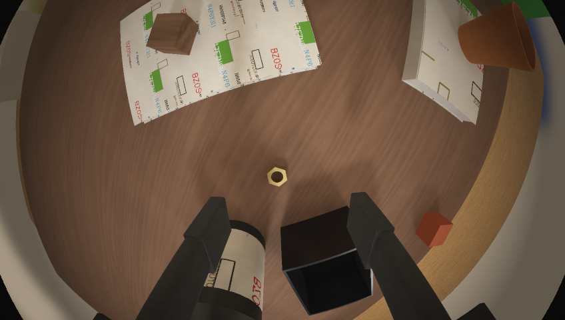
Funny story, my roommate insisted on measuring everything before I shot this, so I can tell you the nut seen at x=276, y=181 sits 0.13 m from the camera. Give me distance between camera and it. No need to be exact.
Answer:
0.13 m
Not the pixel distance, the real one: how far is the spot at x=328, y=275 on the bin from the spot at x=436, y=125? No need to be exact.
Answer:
~0.17 m
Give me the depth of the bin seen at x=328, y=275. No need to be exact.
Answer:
~0.15 m
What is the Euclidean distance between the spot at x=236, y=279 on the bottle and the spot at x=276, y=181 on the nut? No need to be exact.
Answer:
~0.07 m
